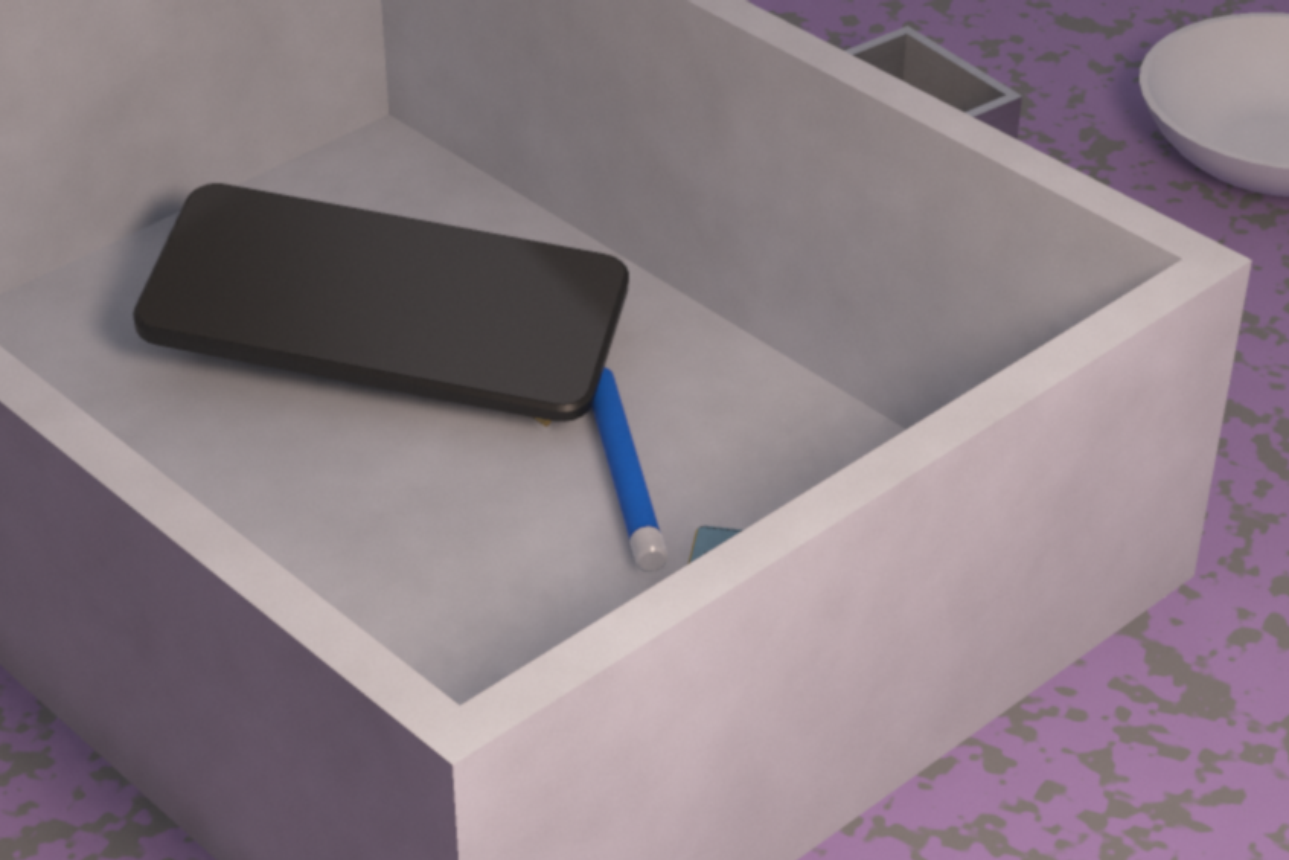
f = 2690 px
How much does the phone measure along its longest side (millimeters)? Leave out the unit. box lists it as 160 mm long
160

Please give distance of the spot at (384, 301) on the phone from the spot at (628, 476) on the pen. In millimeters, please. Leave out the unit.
115

